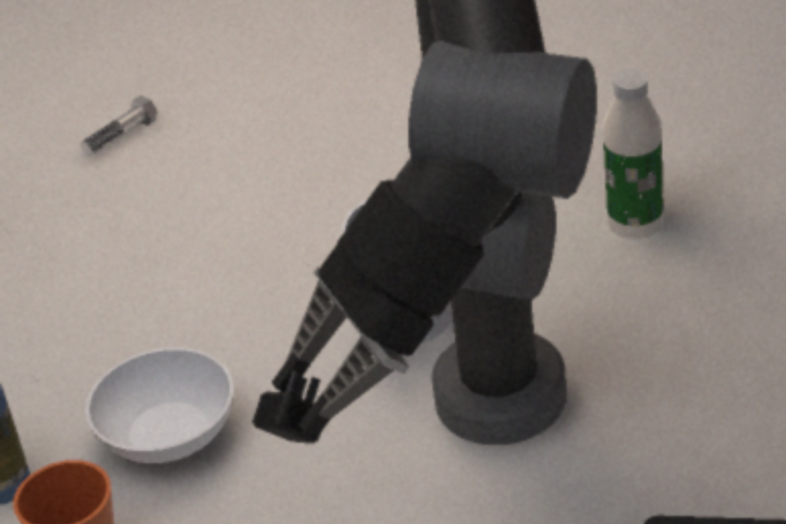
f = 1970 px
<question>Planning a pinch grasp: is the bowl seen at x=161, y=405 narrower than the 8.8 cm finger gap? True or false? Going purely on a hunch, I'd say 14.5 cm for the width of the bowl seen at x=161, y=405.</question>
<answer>False</answer>
